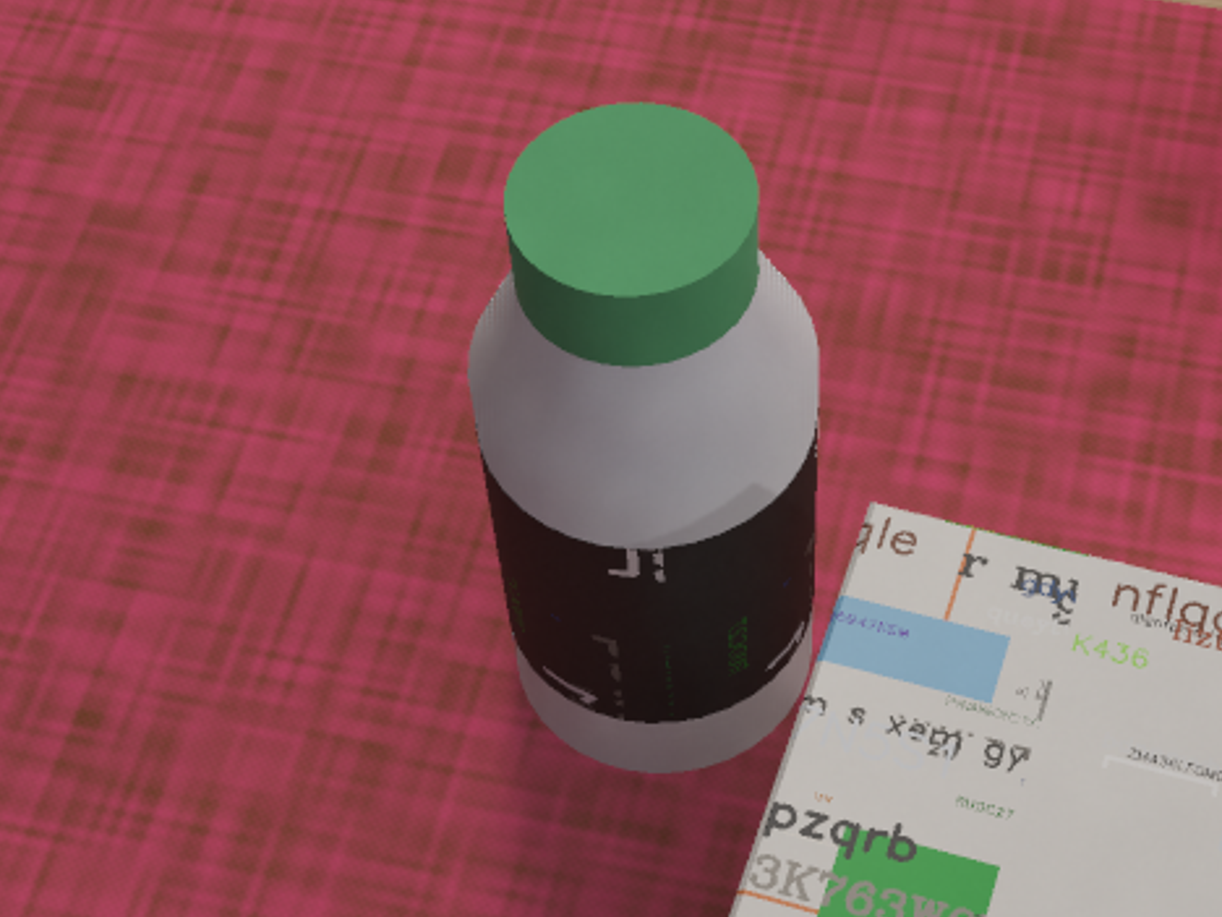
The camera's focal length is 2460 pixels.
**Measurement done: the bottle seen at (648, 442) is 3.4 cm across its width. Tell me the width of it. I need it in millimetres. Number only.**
34

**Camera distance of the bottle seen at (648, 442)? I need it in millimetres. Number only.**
238

